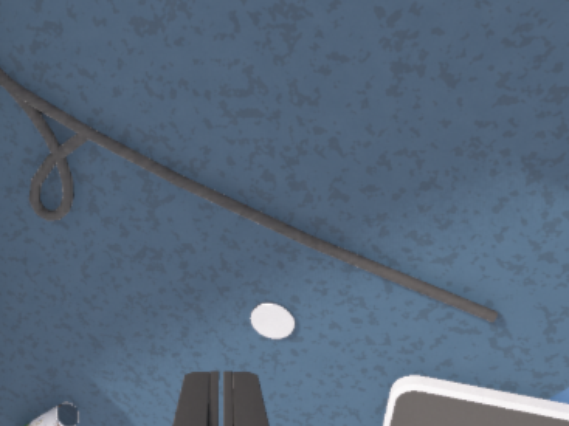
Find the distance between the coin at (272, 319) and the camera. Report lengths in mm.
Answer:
252 mm
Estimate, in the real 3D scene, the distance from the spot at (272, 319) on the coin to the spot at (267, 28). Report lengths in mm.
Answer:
119 mm
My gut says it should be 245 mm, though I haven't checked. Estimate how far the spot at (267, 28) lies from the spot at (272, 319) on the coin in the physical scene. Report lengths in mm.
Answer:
119 mm
